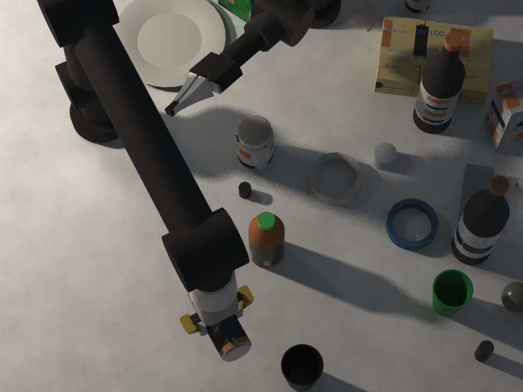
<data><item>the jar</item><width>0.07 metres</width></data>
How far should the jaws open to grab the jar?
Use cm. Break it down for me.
Actual size = 7.0 cm (given)
Answer: 7.0 cm
